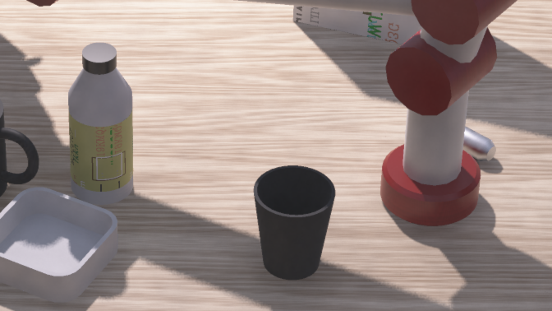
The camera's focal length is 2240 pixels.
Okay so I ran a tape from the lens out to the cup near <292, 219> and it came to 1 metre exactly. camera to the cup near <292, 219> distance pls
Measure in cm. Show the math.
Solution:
Distance ≈ 100.0 cm (your figure)
Answer: 100.0 cm
